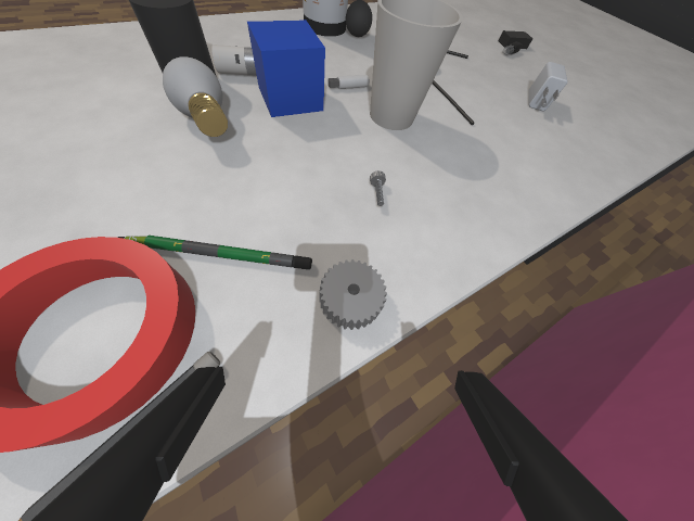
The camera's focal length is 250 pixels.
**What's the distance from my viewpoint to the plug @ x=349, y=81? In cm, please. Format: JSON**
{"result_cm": 30.6}

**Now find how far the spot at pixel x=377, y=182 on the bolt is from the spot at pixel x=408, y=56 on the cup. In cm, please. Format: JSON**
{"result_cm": 10.8}

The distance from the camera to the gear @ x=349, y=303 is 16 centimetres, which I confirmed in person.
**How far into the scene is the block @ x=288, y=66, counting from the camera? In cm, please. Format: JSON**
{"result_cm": 23.7}

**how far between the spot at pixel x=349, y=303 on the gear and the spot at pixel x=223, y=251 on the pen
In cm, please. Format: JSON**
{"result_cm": 9.6}

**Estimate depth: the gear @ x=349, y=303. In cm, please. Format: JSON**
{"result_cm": 16}

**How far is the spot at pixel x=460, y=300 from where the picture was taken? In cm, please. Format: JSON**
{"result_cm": 19}

